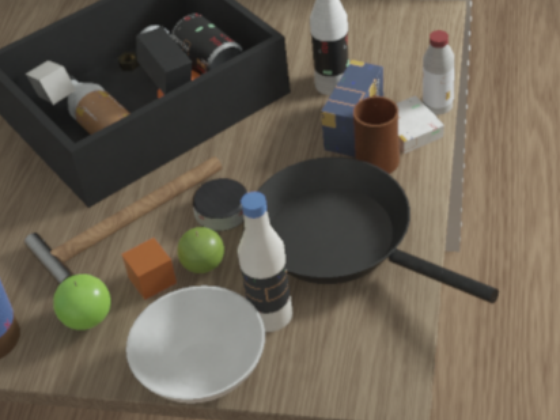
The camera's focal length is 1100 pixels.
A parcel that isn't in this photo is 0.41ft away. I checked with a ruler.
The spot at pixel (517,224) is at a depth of 8ft.
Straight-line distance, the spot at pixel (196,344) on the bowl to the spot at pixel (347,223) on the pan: 1ft.
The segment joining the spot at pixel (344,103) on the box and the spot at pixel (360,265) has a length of 1ft.
